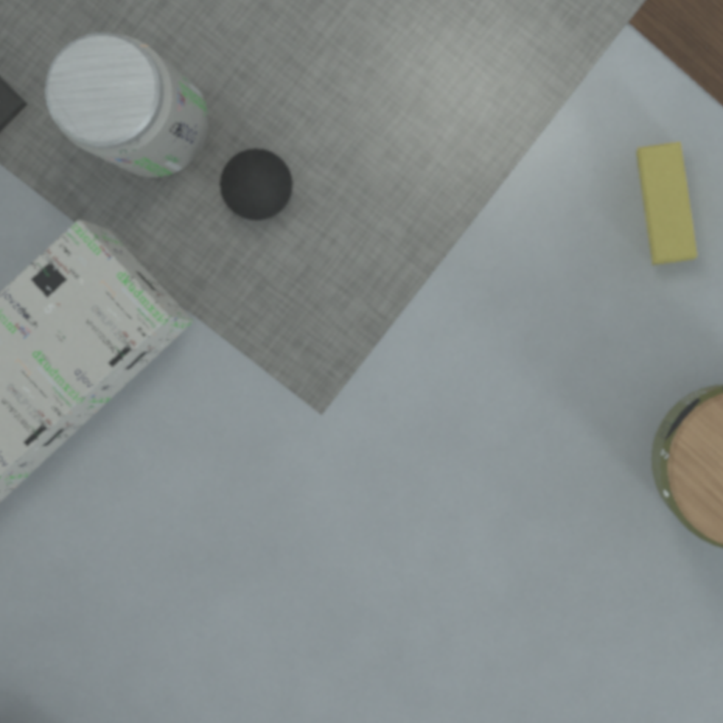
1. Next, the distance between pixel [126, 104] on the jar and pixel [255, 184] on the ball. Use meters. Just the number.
0.106
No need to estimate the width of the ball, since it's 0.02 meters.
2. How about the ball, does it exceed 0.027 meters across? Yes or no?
No
